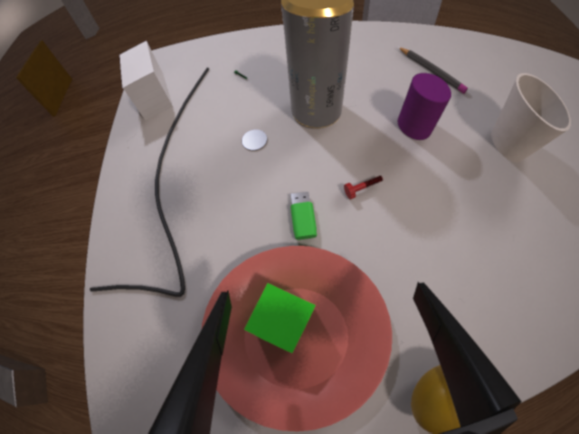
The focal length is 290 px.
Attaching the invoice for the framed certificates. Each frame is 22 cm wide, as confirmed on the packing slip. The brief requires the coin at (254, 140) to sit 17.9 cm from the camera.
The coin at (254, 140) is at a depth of 27.9 cm.
